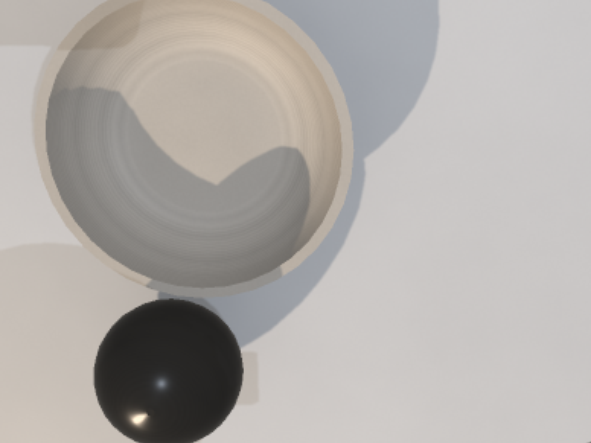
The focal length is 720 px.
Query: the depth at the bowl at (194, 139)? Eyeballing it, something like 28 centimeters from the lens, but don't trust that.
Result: Estimated at 20.7 centimeters.
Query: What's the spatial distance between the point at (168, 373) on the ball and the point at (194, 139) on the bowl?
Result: Roughly 6.6 centimeters.
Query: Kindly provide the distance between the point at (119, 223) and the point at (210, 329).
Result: Looks like 4.1 centimeters.
